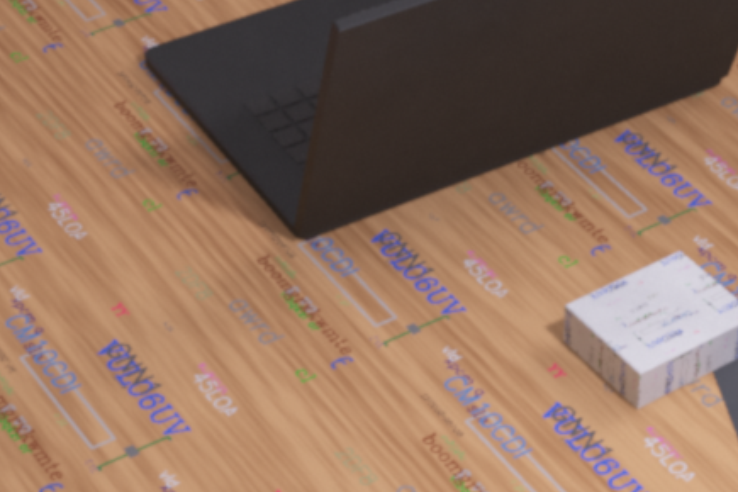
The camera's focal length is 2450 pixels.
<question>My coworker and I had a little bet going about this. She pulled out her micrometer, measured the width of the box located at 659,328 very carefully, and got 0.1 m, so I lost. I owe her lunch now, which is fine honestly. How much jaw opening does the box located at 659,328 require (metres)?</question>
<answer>0.1</answer>
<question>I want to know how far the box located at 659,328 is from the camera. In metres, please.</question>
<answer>1.51</answer>
